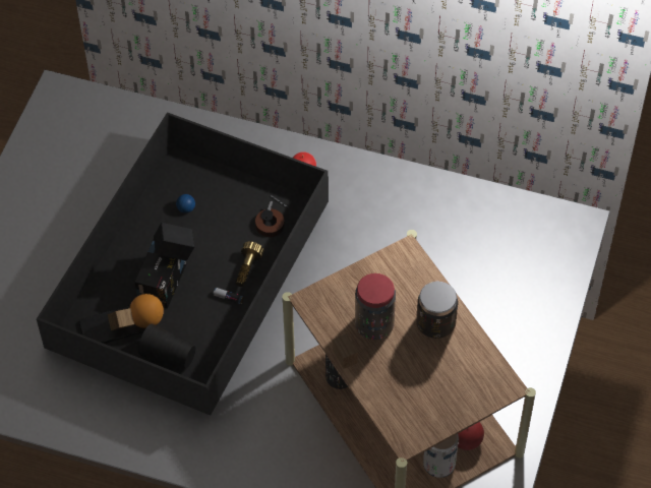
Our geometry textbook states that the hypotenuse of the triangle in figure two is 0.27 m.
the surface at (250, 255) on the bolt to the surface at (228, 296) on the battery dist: 0.11 m
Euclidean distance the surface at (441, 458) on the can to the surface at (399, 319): 0.29 m
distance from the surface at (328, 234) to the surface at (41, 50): 1.71 m
